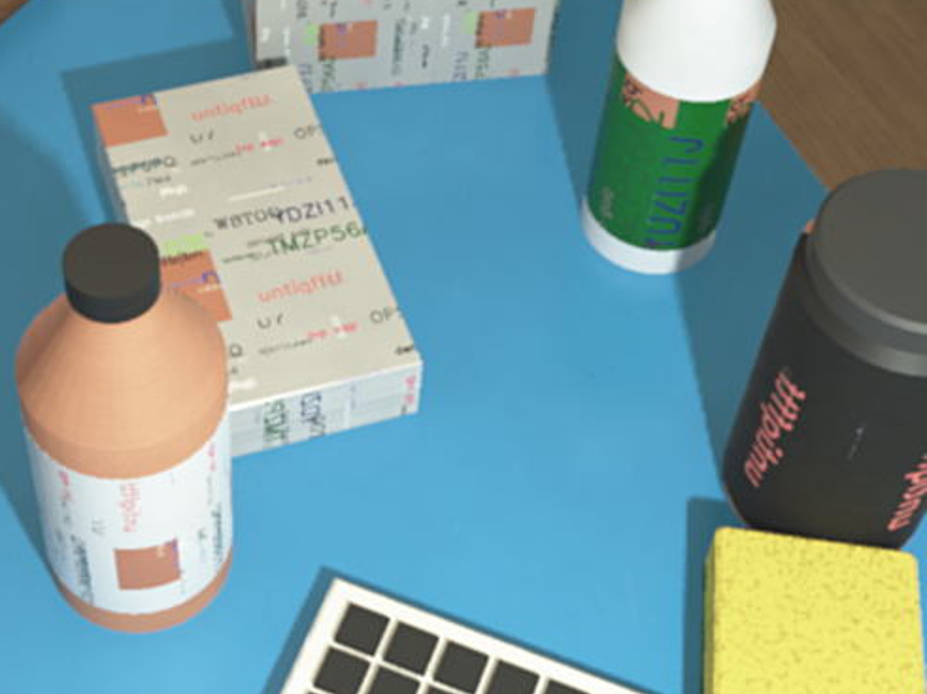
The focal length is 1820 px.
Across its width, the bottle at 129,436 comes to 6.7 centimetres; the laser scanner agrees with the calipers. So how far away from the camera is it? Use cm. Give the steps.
Actual size ≈ 6.7 cm (as stated)
Edges: (25, 431), (229, 424)
Size in pixels = √((229 - 25)² + (431 - 424)²) = 204 px
Depth = focal length · actual size / size in pixels = 1820 · 6.7 / 204 = 59.8 cm
